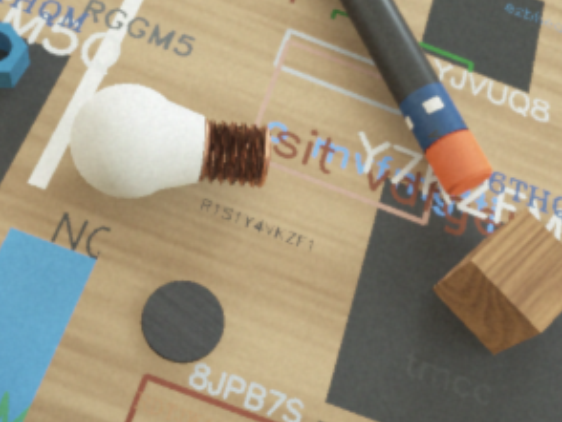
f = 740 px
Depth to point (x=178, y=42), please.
0.217m

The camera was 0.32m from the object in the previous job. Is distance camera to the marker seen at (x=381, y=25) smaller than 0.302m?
Yes

